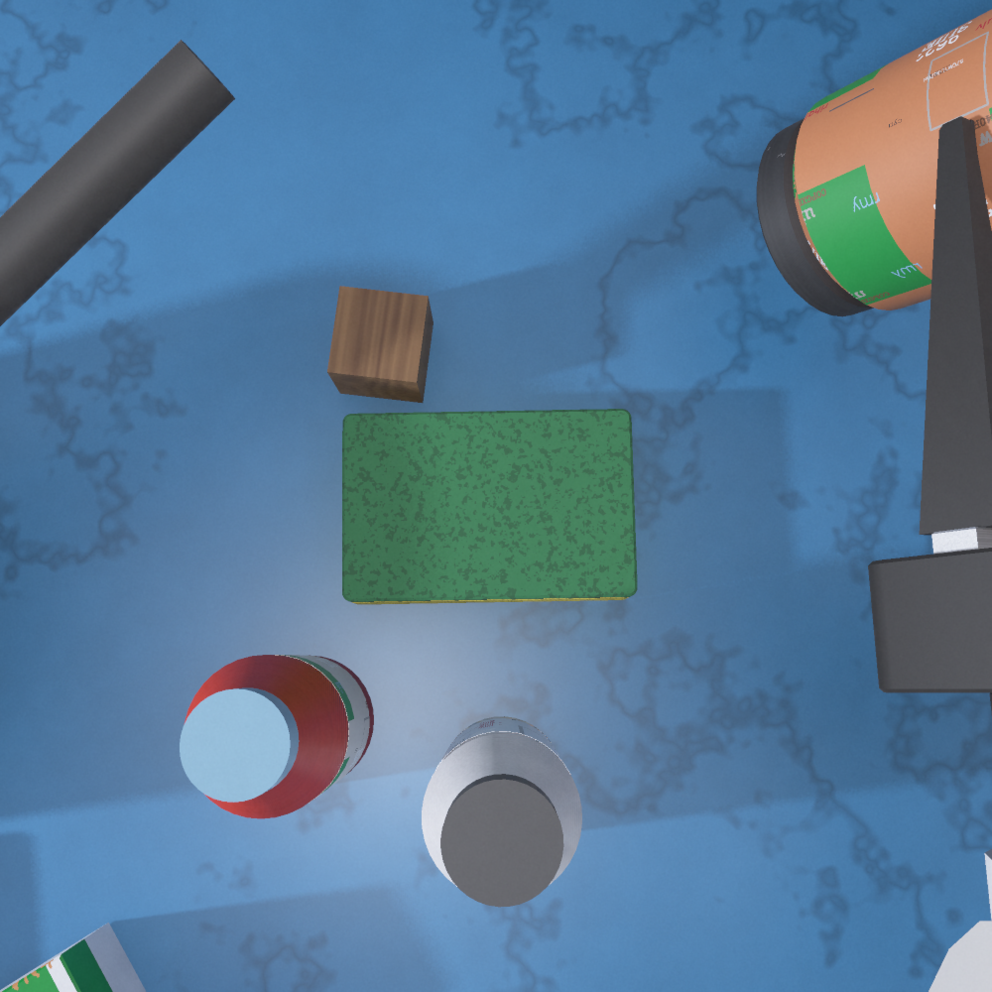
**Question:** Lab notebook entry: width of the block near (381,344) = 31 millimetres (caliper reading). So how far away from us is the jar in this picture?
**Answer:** 282 millimetres.

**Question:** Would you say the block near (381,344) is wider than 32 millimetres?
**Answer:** No.

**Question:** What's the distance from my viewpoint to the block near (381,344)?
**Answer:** 351 millimetres.

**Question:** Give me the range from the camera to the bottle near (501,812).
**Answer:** 235 millimetres.

